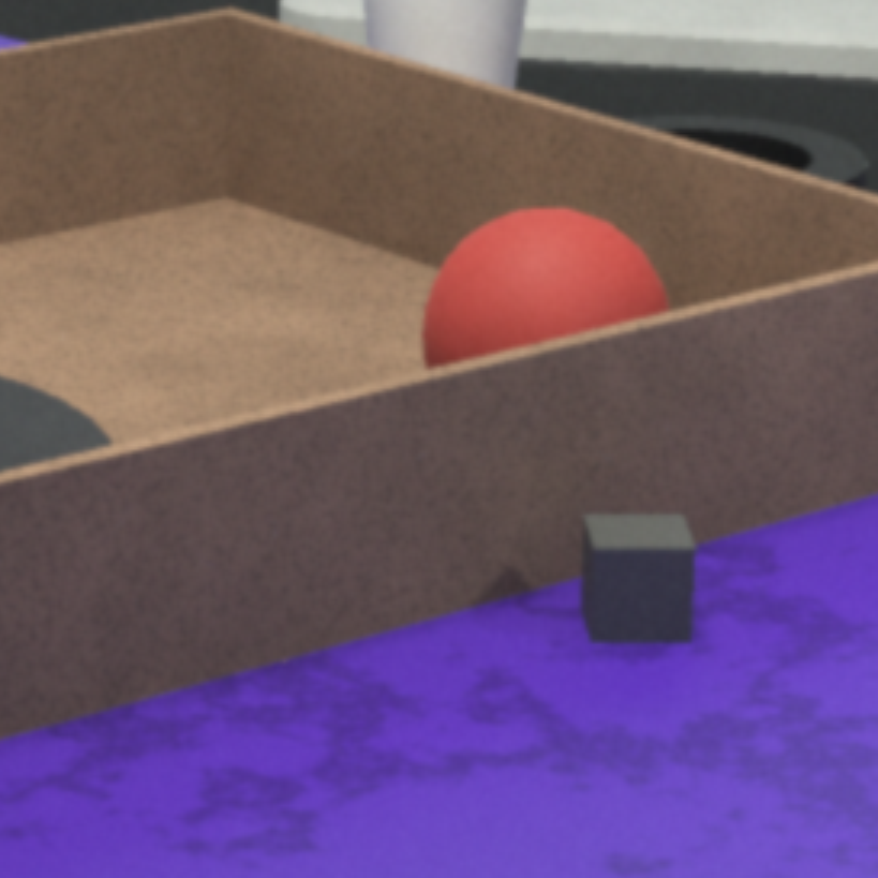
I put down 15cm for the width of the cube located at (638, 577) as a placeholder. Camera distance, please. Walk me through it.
True size ≈ 3.2 cm
Endpoints: (583, 578), (693, 578)
Apparent size = 693 - 583 = 110 px
Focal length ≈ 4980 px
Distance = focal length · true size / apparent size = 4980 · 3.2 / 110 = 144.9 cm
